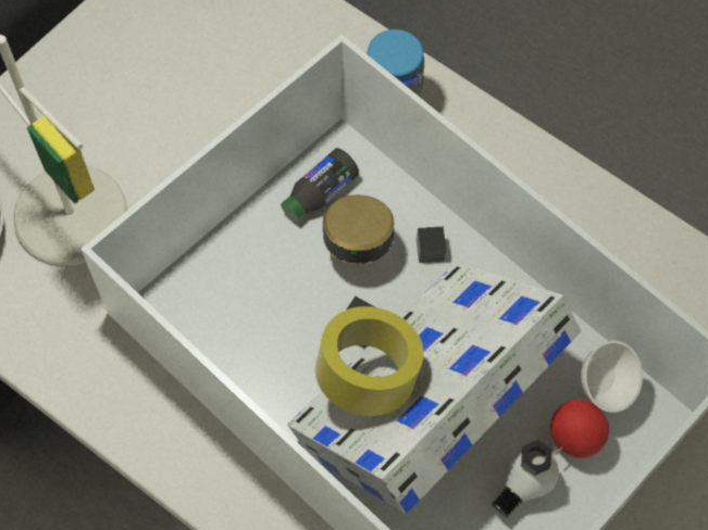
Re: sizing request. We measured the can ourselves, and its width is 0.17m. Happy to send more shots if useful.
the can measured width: 0.17m.
